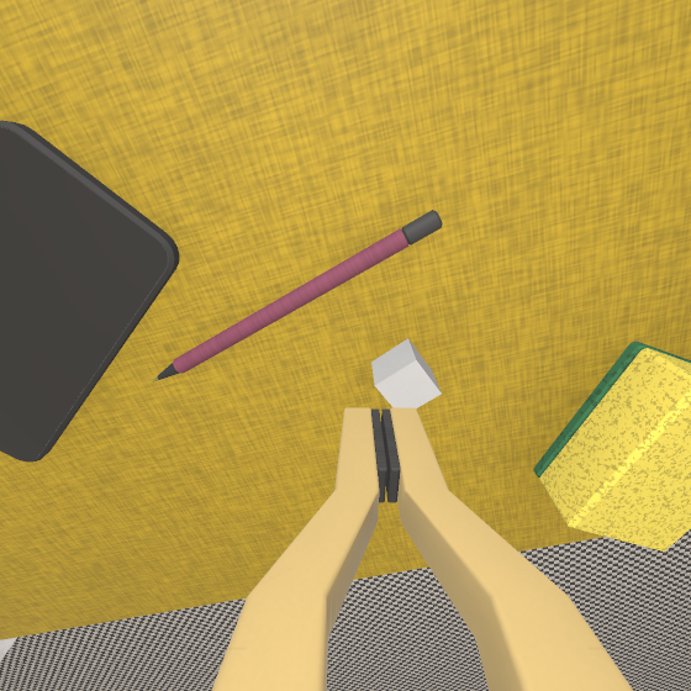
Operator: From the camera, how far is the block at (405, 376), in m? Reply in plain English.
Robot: Estimated at 0.15 m.
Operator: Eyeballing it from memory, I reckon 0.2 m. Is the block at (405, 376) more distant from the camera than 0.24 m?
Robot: nope
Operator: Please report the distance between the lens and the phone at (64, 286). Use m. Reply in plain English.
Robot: Looks like 0.15 m.
